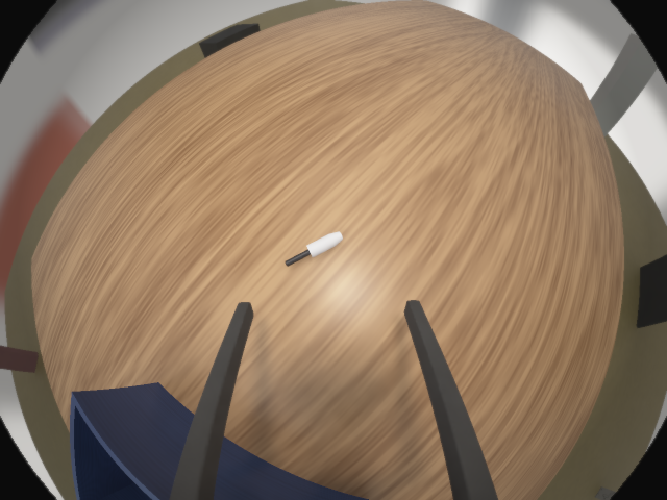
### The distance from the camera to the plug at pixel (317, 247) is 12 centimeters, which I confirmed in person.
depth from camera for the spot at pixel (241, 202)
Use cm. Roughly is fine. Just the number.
14

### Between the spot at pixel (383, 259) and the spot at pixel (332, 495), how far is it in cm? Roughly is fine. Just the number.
14

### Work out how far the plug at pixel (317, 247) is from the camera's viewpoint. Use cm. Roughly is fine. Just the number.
12

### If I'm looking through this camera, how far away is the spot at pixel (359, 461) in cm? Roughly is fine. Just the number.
9

